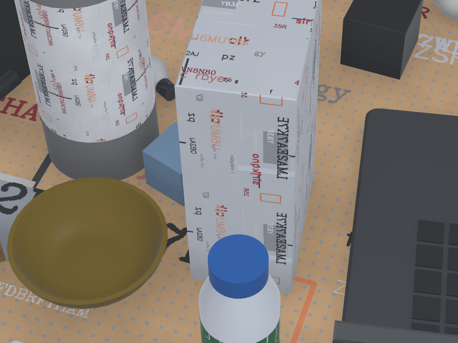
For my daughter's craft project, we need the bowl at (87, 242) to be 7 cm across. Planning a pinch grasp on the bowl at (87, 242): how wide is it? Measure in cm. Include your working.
Depth ≈ 65.7 cm
Edge pixels: (12, 269), (164, 216)
Apparent size = √((164 - 12)² + (269 - 216)²) = 161 px
Focal length ≈ 1110 px
Actual size = depth · apparent size / focal length = 65.7 · 161 / 1110 = 9.5 cm
